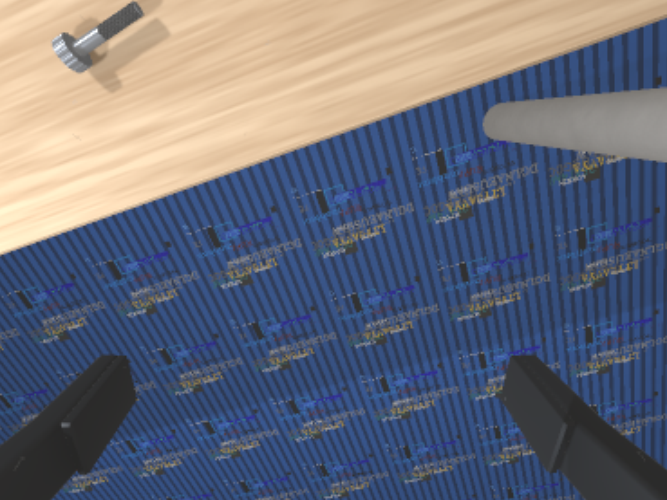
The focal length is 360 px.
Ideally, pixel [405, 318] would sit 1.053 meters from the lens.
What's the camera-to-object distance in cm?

116.3 cm

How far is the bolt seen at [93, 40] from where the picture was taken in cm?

20.5 cm

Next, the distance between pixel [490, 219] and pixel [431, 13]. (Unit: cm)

92.8 cm

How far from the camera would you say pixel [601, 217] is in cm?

105.1 cm

